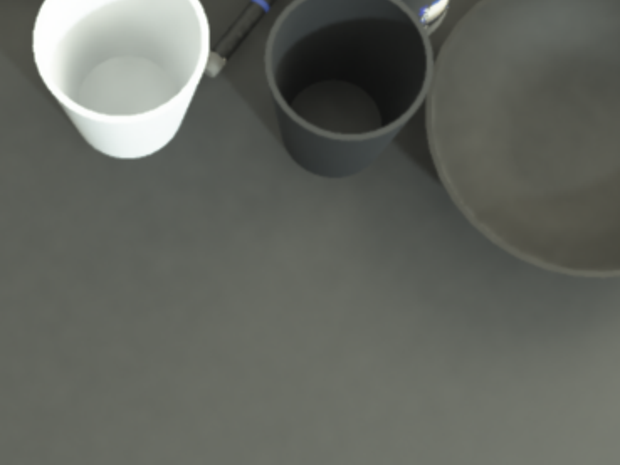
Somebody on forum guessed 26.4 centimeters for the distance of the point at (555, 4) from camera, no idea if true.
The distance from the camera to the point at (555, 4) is 97 centimeters.
